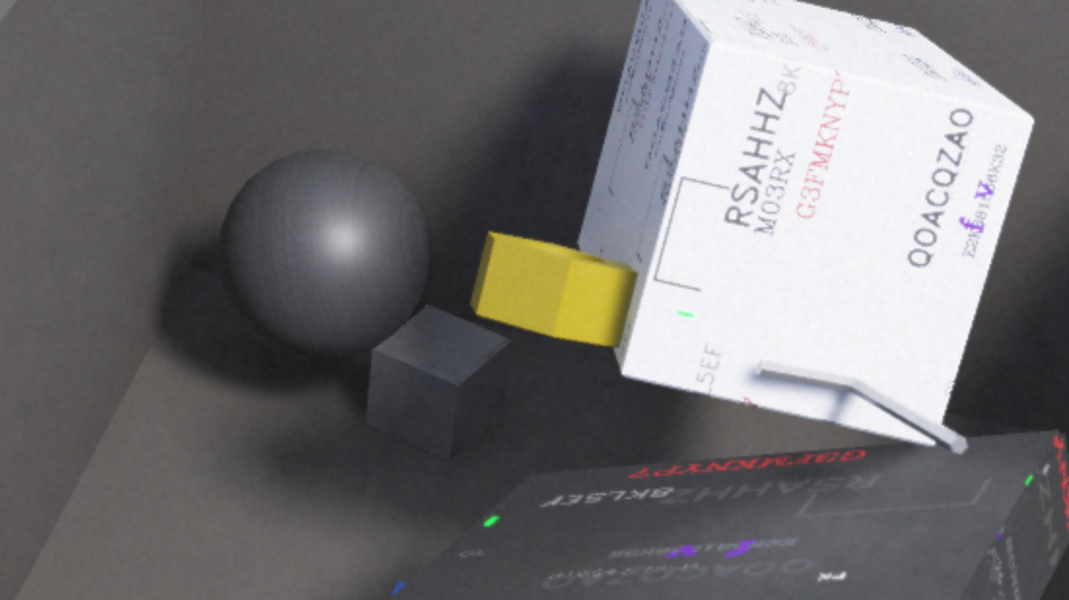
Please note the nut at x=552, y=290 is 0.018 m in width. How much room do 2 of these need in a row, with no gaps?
0.036 m.
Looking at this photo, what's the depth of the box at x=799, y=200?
Around 0.555 m.
